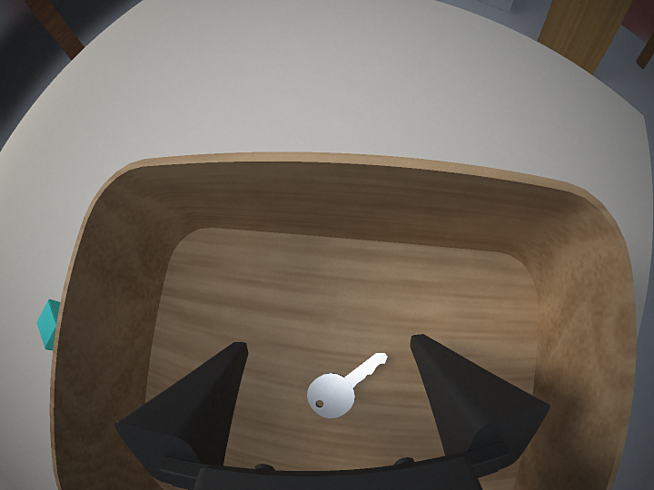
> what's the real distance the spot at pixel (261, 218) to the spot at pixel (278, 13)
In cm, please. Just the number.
29.5
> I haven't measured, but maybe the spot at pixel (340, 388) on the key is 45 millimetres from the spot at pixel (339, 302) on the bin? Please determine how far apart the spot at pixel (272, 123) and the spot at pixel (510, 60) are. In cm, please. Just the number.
23.7
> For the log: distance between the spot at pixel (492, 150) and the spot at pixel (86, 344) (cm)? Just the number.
26.7
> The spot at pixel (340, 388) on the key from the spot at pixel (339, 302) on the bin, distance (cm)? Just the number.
4.4
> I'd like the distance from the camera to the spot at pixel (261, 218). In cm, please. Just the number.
14.7
